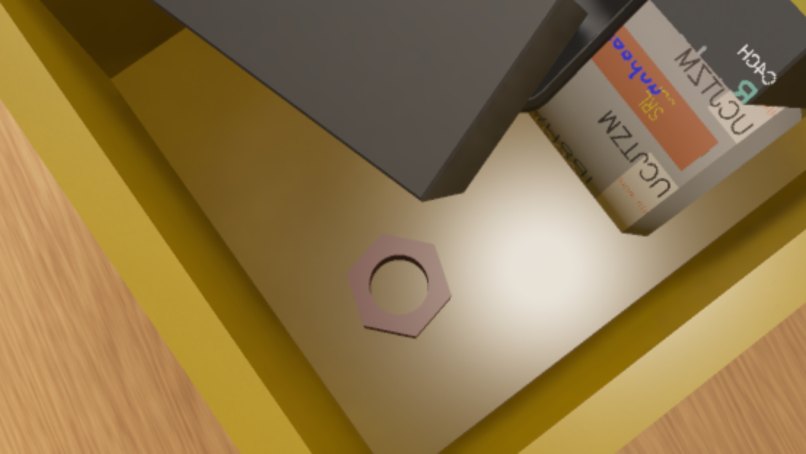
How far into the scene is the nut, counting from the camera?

Roughly 0.43m

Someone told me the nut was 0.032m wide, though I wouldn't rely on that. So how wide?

Roughly 0.031m

